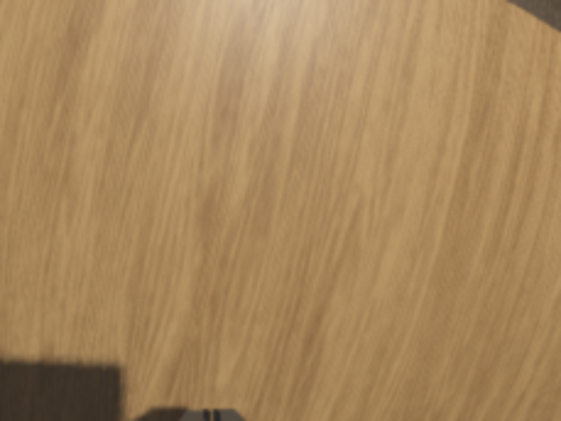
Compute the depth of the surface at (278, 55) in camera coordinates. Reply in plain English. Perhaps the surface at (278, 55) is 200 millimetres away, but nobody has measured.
It's about 197 millimetres away.
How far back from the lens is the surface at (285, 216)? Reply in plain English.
About 208 millimetres.
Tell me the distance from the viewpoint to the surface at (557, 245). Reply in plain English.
Approximately 247 millimetres.
